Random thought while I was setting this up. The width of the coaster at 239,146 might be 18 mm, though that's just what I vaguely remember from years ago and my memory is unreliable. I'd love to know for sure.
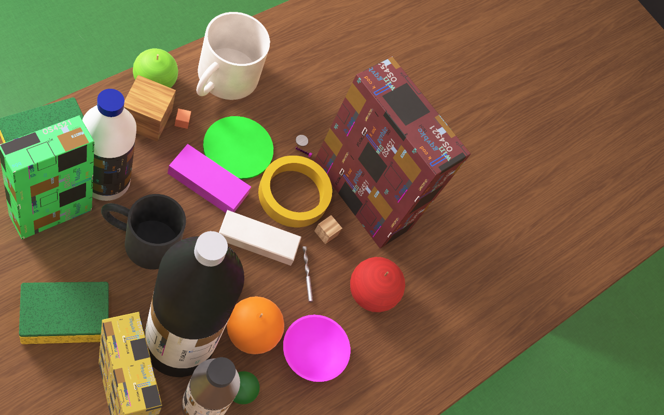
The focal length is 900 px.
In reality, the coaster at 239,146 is 98 mm wide.
